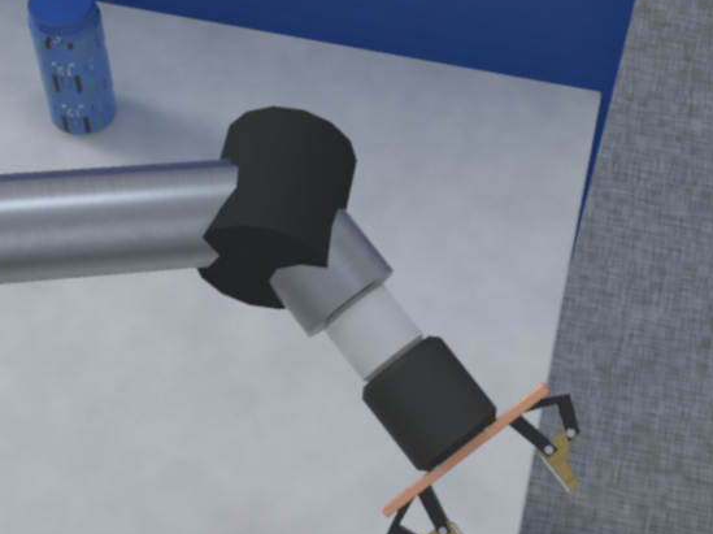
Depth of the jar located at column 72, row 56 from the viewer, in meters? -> 1.211
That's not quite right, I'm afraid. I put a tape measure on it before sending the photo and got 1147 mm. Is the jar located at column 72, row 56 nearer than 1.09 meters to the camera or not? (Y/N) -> N
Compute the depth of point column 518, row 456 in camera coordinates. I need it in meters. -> 1.06
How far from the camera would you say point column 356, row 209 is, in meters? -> 1.191
